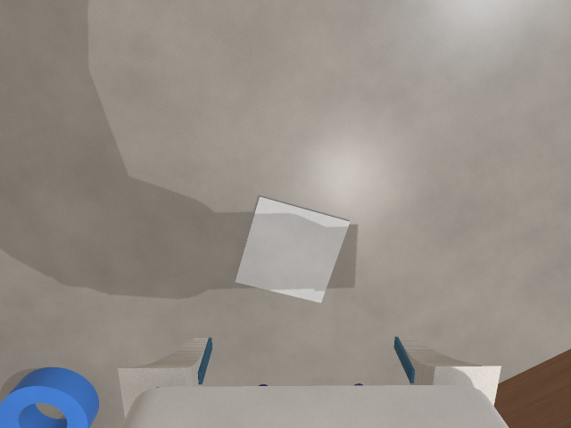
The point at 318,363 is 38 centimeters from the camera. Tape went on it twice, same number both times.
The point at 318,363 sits 38 centimeters from the camera.
